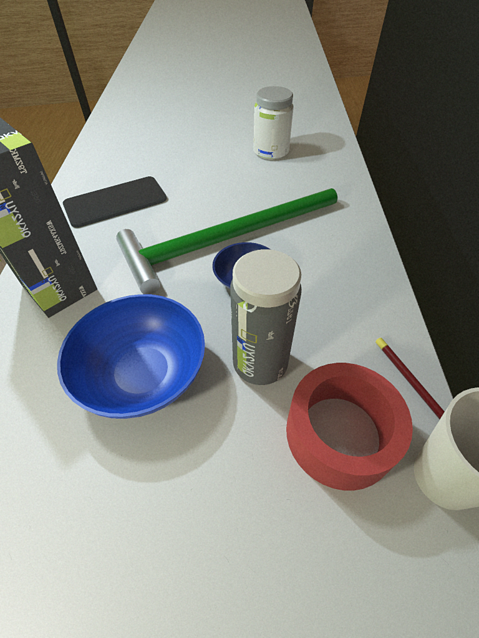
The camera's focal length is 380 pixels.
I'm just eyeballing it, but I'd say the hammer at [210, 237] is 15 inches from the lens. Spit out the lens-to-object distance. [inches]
20.7
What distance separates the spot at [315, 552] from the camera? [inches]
12.2
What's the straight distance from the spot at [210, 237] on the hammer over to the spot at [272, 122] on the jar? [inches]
10.2
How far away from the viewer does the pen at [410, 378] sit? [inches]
15.8
